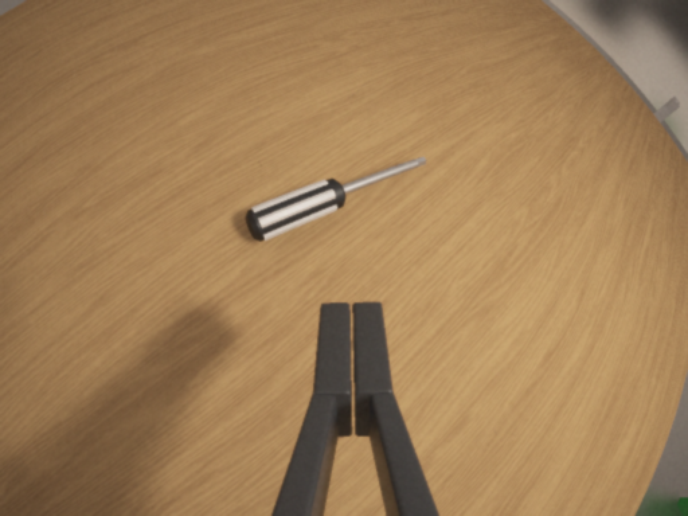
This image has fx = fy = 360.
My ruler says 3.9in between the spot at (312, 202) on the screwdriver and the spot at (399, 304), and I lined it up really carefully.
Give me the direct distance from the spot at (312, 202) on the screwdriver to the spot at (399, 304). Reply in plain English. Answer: Straight line: 3.9in.
